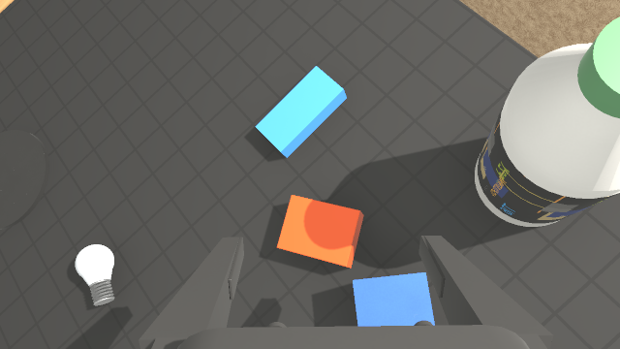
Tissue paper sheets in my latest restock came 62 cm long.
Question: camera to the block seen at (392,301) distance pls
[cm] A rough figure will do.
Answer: roughly 23 cm

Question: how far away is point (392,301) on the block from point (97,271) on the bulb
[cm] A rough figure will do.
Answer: roughly 20 cm

